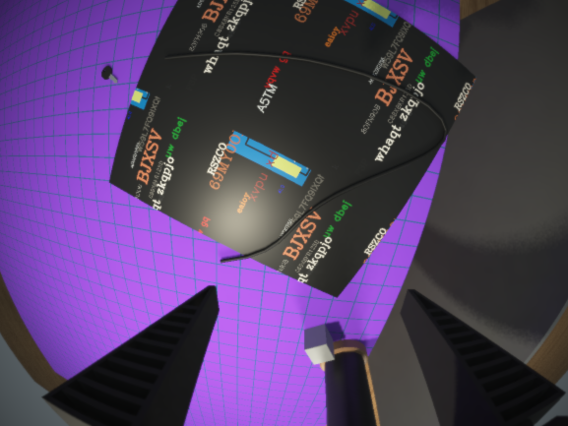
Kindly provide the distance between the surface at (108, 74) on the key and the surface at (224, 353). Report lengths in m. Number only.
0.521
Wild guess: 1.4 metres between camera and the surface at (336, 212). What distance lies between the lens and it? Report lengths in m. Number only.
0.326
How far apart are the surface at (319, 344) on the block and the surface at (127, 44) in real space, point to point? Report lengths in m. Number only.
0.525
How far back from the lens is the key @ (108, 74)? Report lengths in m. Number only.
0.272
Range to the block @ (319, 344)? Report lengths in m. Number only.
0.357
